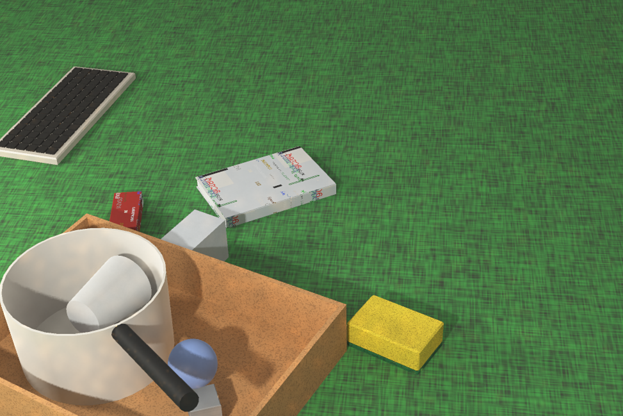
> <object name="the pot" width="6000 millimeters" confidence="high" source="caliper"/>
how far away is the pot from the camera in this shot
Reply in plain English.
Approximately 1087 millimeters.
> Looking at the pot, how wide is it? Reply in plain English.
I think there's been a mix-up: it looks like 187 millimeters, not 6000 millimeters.
